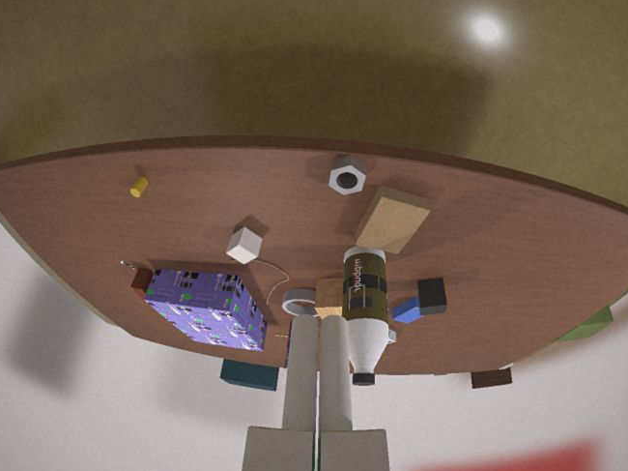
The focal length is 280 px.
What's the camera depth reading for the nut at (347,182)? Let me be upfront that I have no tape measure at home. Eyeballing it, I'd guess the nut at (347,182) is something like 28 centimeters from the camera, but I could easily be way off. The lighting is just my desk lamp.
32.4 centimeters

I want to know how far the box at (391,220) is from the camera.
34.5 centimeters

